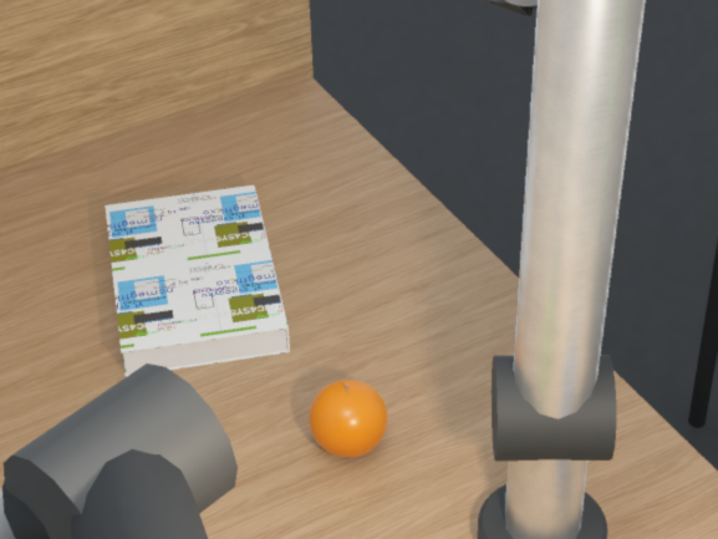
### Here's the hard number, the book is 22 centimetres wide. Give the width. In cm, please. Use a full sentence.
The span of the book from edge to edge is 22 centimetres.

